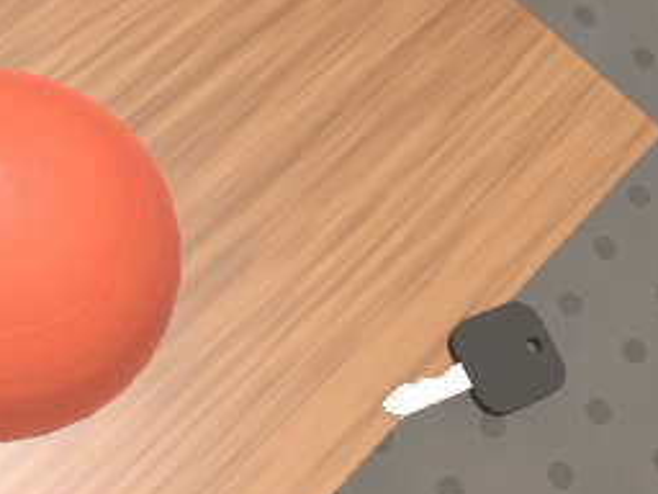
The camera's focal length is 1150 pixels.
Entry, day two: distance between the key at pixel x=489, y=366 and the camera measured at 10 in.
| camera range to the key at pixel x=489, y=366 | 10 in. |
